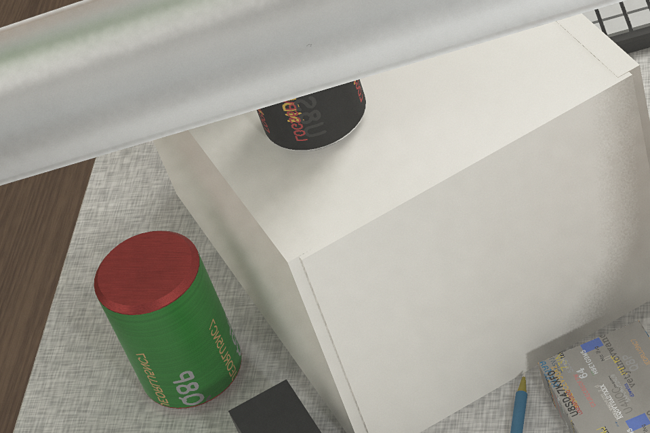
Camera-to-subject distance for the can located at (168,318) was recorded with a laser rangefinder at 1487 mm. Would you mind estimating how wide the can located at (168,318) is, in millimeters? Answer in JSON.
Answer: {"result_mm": 86}
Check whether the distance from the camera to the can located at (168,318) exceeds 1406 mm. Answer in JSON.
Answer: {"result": true}
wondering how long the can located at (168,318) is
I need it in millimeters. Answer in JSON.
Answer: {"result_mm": 149}
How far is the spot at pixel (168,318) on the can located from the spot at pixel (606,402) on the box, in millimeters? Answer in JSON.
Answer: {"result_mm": 339}
